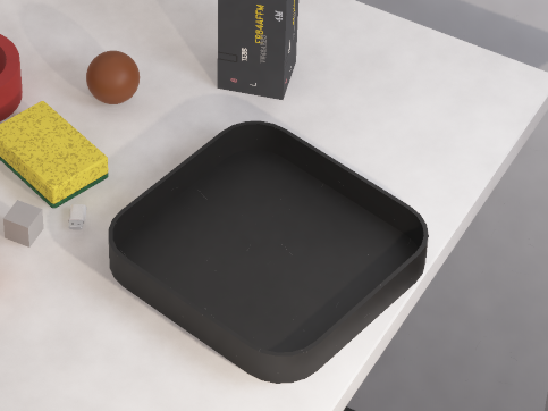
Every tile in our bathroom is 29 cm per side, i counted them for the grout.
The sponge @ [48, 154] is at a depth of 226 cm.
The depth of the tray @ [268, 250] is 221 cm.
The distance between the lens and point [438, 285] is 293 cm.
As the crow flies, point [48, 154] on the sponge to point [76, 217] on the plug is 8 cm.
